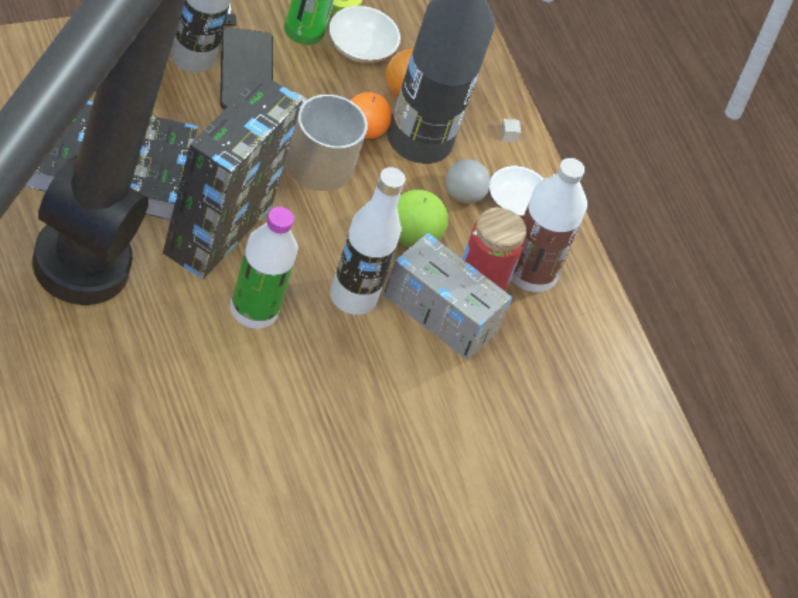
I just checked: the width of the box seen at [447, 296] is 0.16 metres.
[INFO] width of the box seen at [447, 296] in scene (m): 0.16
